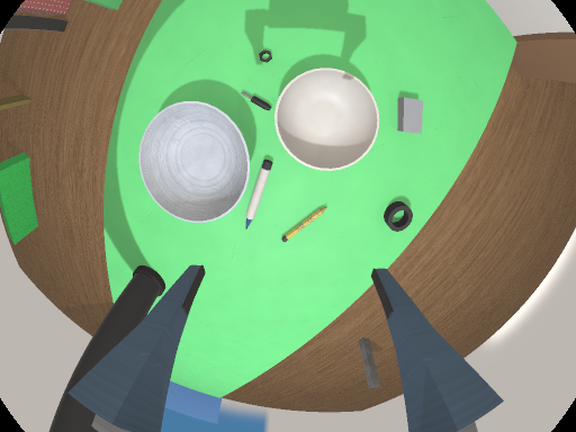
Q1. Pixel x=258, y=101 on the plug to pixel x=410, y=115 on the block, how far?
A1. 215 mm.

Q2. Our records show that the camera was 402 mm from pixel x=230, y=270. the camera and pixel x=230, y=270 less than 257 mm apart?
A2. No.

